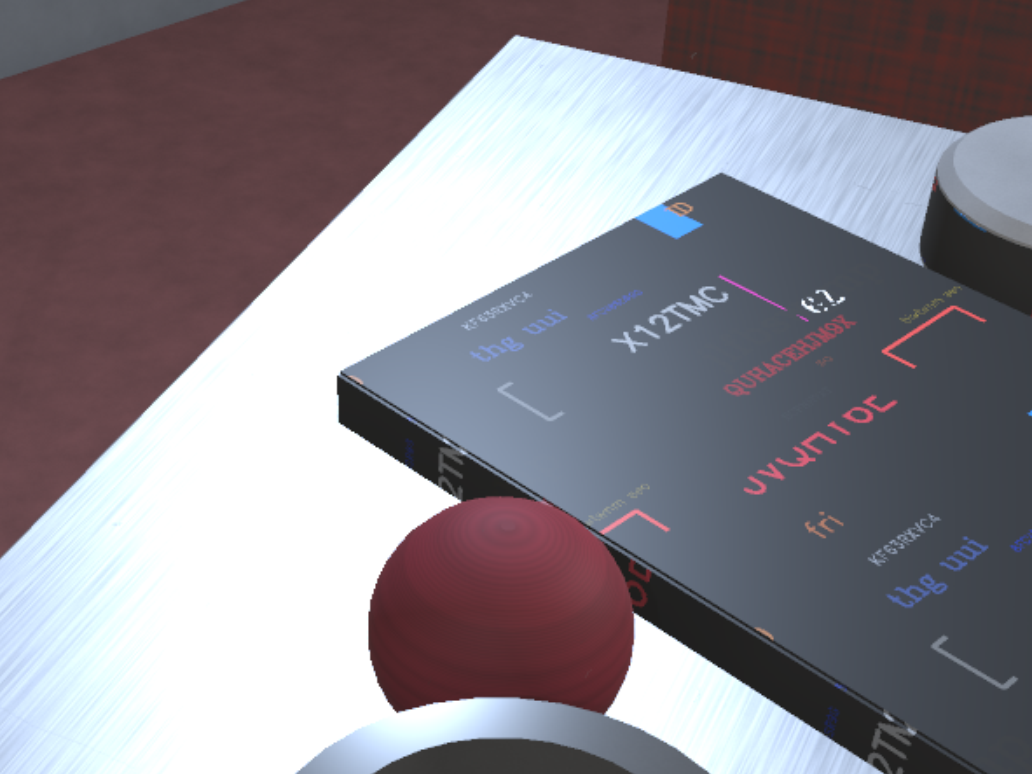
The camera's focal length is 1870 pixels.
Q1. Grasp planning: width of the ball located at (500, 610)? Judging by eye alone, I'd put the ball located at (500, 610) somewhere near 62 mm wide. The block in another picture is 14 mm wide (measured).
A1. 57 mm

